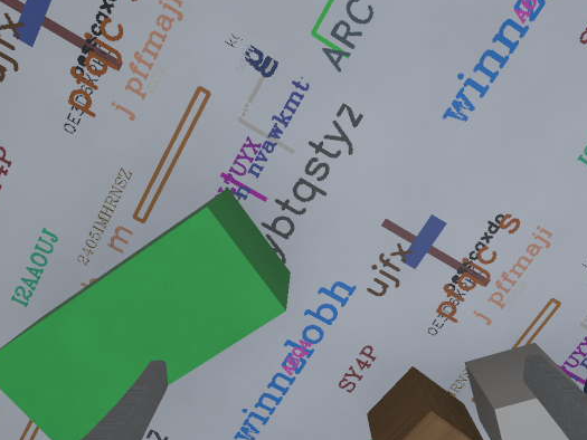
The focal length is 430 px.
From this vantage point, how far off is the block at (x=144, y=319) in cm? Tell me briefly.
Maybe 15.4 cm.
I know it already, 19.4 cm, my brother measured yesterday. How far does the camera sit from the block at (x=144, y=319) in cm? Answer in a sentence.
It's 19.4 cm, as stated.
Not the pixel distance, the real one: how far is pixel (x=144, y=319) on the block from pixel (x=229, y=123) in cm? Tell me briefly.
10.3 cm
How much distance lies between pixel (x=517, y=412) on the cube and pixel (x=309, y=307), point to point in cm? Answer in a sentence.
I get 11.8 cm.
